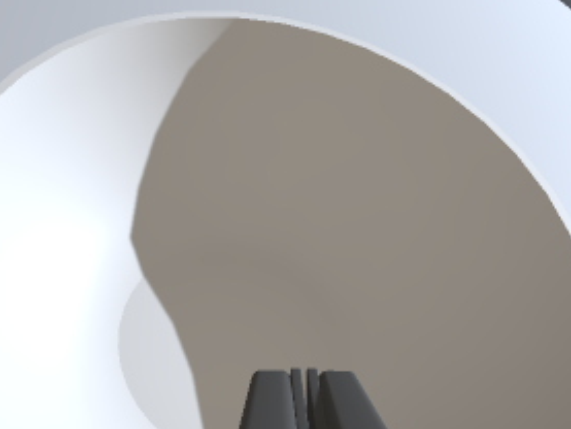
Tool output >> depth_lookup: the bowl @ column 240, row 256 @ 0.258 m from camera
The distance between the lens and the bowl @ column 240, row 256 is 0.258 m.
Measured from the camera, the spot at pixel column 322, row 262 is 0.263 m away.
